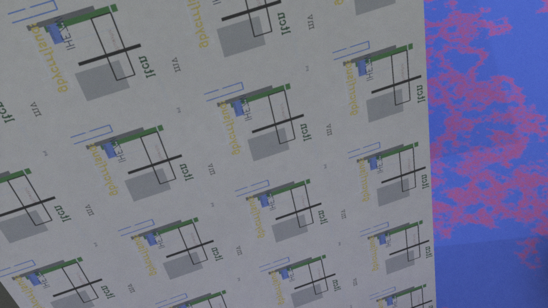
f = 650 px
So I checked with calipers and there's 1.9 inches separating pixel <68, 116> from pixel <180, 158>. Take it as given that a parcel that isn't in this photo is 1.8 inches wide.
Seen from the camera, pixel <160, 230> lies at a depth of 11.3 inches.
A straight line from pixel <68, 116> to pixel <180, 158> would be 1.9 inches long.
